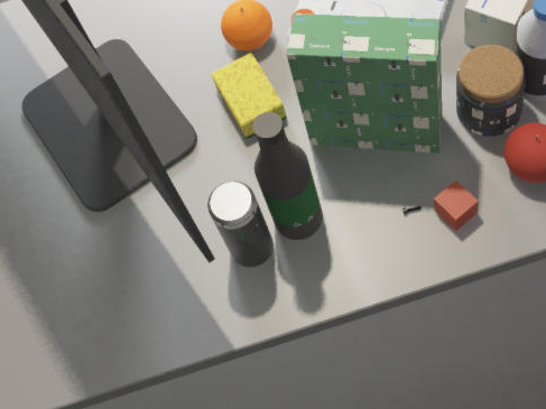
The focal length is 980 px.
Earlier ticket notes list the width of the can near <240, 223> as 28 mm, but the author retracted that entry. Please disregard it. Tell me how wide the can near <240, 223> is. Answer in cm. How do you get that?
Depth ≈ 107.4 cm
Edge pixels: (221, 234), (262, 213)
Apparent size = √((262 − 221)² + (234 − 213)²) = 46 px
Real size = depth × apparent size / focal length = 107.4 × 46 / 980 = 5.0 cm
